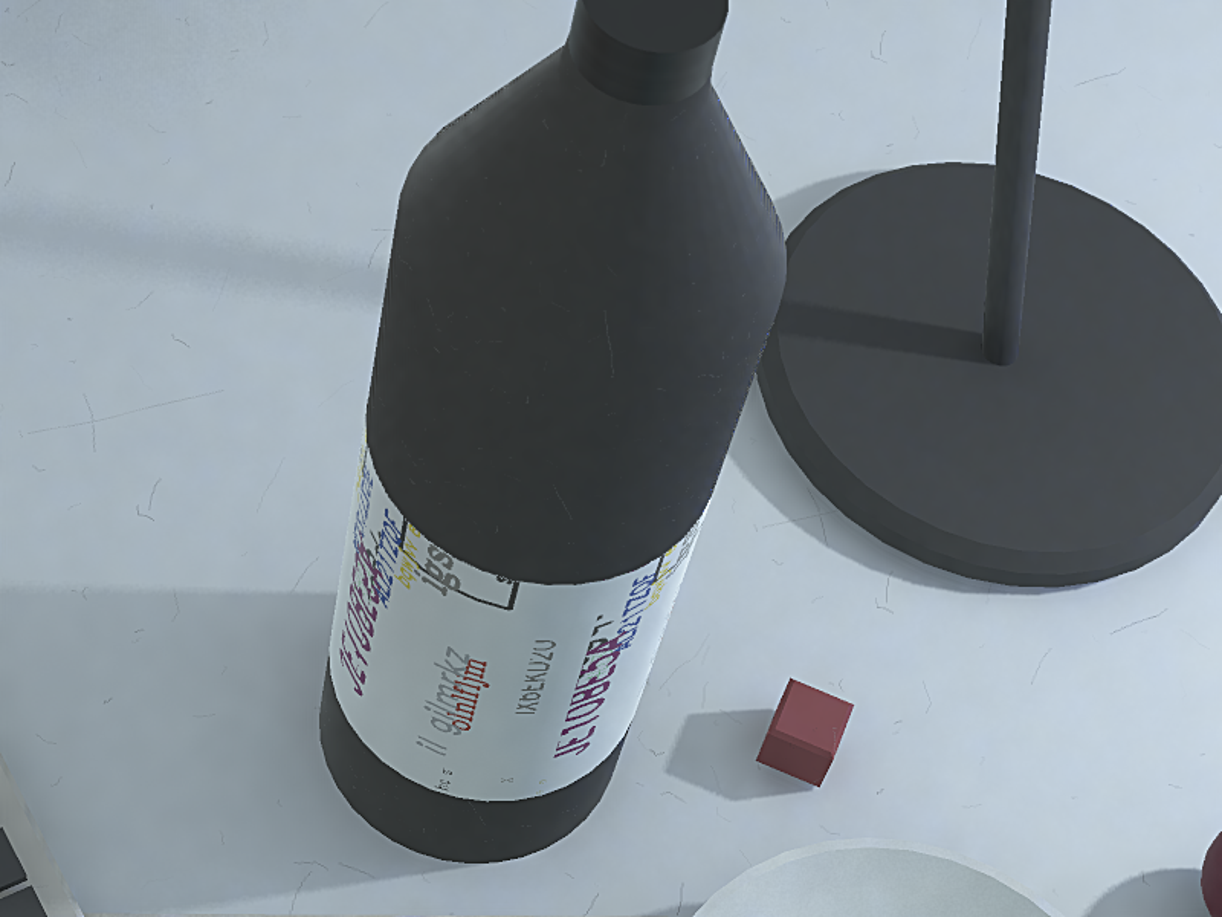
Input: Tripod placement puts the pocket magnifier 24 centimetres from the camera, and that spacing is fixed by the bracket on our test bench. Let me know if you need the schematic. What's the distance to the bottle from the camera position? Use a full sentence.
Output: The depth at the bottle is 60 centimetres.
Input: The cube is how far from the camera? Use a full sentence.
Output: Seen from the camera, the cube lies at a depth of 79.7 centimetres.
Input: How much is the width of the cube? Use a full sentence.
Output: The cube has a width of 2 centimetres.
